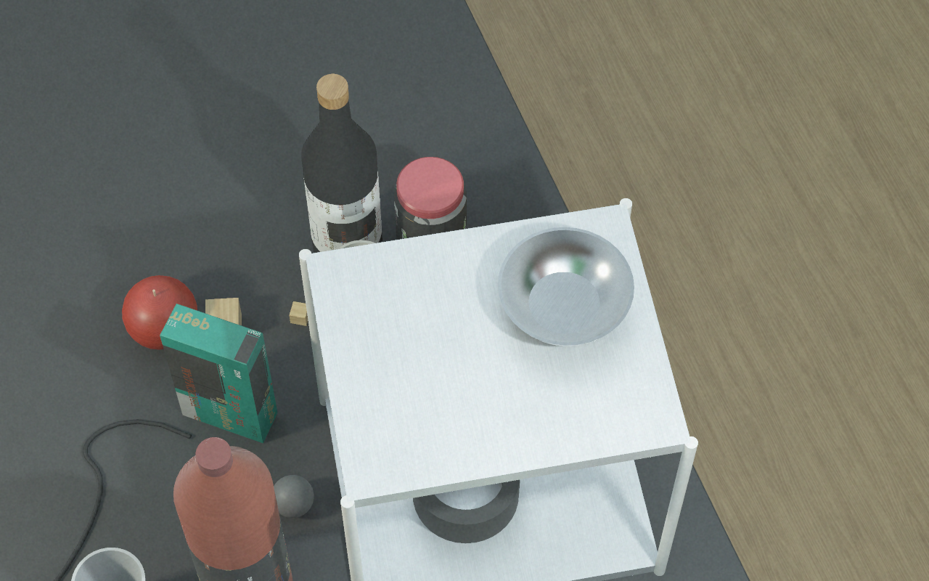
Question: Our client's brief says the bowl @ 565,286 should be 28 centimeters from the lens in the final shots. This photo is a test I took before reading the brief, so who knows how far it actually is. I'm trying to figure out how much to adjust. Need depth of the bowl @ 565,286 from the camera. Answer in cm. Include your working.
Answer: Physical size ~ 11.9 cm
Edges: (498, 286), (633, 286)
Size in pixels = 633 - 498 = 135 px
Focal length ~ 1890 px
Depth = focal length * physical size / size in pixels = 1890 * 11.9 / 135 = 166.6 cm
